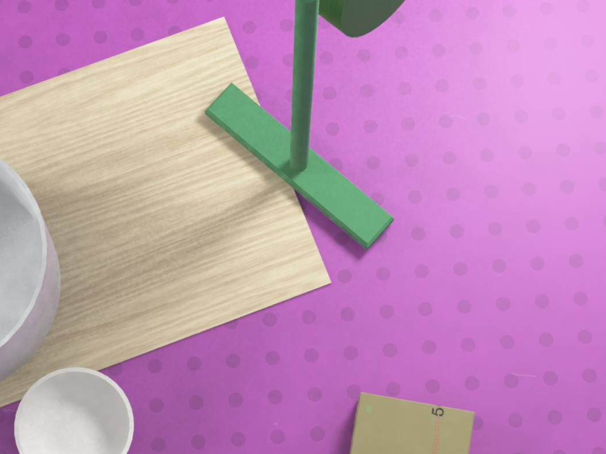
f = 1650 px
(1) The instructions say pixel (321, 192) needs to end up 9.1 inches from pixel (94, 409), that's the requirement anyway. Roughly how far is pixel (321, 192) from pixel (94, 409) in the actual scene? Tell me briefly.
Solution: Between pixel (321, 192) and pixel (94, 409), the distance is 9 inches.
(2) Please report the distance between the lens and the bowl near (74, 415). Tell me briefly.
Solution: Along the camera's viewing axis, the bowl near (74, 415) is 46.4 inches out.
